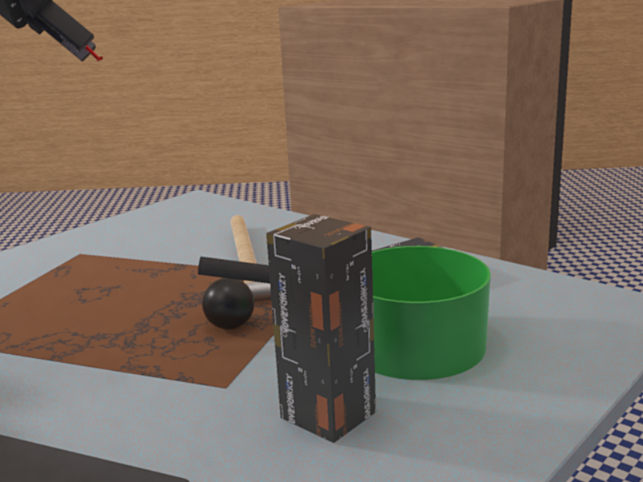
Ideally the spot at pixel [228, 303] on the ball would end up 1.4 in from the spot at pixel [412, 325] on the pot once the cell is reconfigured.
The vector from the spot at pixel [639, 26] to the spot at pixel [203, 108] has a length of 98 in.
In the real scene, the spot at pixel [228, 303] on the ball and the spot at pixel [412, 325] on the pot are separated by 9.7 in, point to point.
